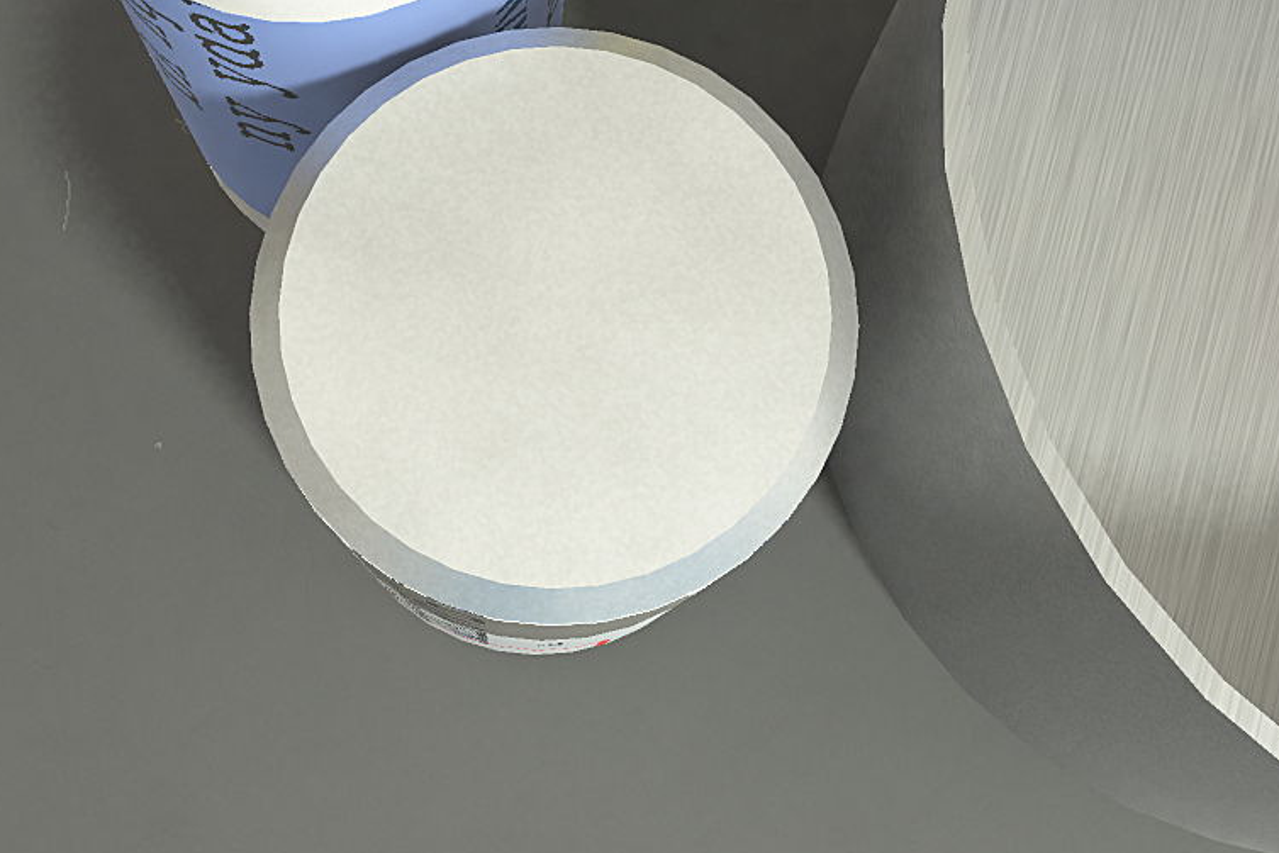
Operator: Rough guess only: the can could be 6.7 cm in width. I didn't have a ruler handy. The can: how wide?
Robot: 7.3 cm
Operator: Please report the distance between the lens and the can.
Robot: 21.5 cm
